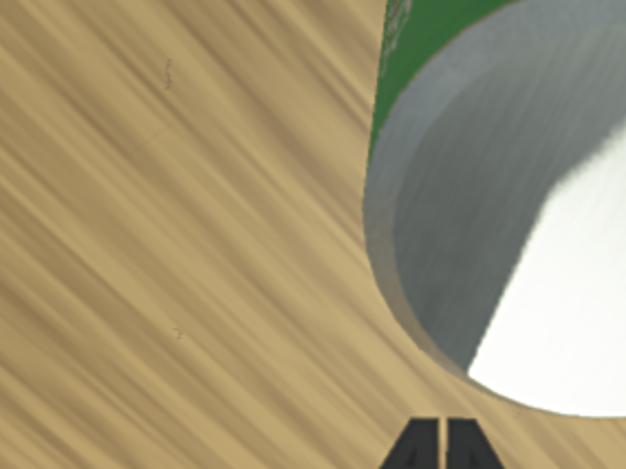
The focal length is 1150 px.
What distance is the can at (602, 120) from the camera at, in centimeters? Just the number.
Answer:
13.1
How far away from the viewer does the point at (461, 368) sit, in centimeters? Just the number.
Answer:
15.3
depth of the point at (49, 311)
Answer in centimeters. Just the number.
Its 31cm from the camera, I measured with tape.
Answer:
31
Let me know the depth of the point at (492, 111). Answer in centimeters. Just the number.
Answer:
13.2
